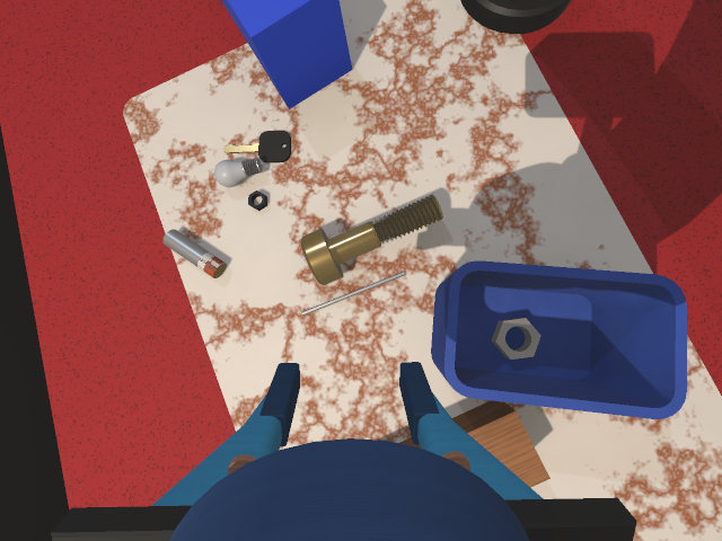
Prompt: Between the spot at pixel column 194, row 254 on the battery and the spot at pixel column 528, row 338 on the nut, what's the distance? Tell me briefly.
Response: Close to 24.6 cm.

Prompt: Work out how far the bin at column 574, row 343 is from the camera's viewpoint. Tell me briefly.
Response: Somewhere near 26.8 cm.

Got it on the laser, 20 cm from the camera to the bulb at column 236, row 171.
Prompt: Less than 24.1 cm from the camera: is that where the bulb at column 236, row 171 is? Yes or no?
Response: Yes.

